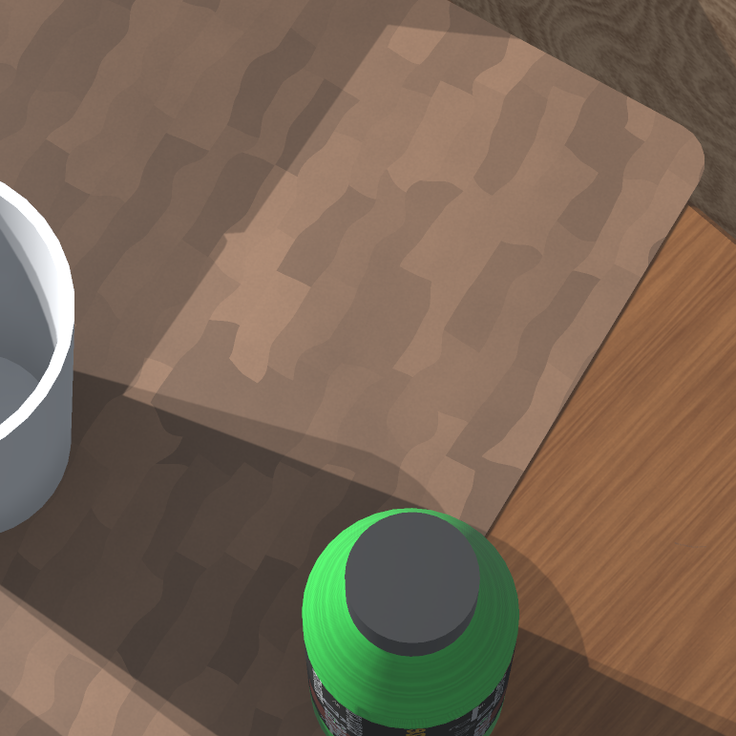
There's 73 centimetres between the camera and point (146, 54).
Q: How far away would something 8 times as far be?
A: 584 centimetres
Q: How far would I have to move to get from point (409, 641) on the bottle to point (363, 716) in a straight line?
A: 4 centimetres
